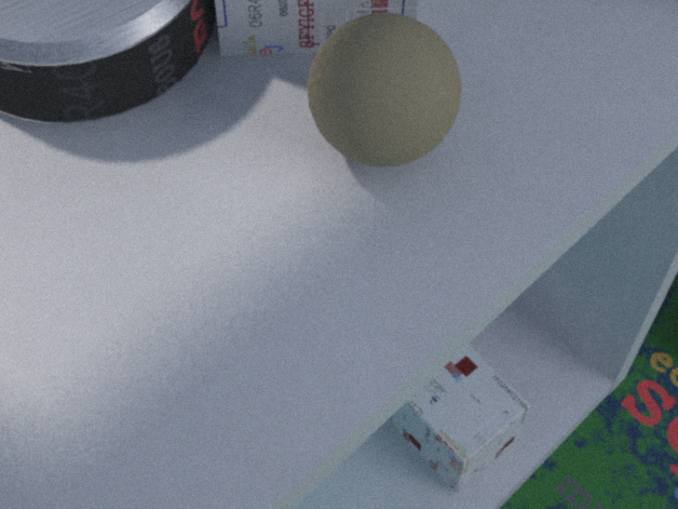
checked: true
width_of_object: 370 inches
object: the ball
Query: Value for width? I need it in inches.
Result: About 1.6 inches, going by the photo. Is 370 inches a typo?
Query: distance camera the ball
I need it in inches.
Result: Roughly 11.3 inches from the viewpoint.
